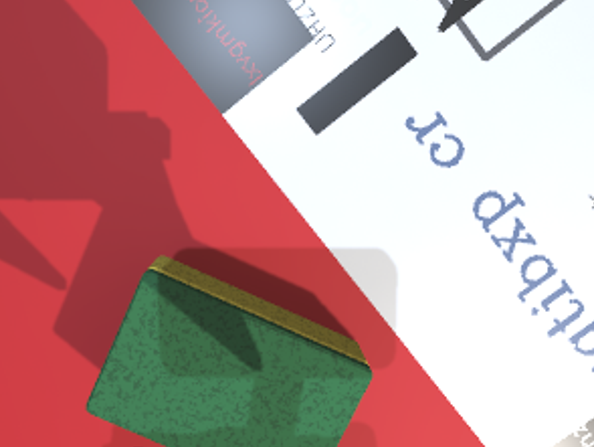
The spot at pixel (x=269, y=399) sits 19 cm from the camera.
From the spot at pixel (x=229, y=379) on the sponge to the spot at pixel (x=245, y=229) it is 5.6 cm.
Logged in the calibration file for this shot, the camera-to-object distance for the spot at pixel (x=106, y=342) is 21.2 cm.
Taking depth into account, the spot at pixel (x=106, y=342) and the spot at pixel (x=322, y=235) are 9.6 cm apart.
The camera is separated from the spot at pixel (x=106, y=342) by 21.2 cm.
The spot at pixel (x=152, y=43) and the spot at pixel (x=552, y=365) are 19.8 cm apart.
